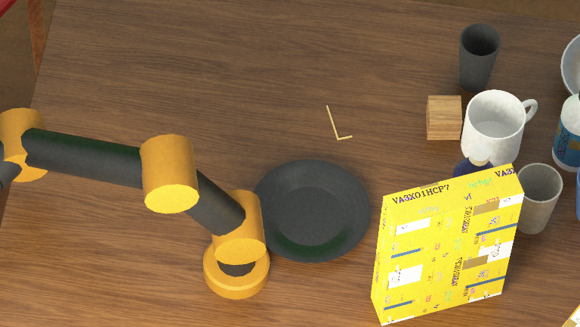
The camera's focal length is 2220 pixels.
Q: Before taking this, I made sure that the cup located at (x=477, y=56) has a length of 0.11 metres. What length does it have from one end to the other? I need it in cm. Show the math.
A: True size ~ 11.0 cm (from the question)
No estimate is needed, so the answer is 11.0 cm.
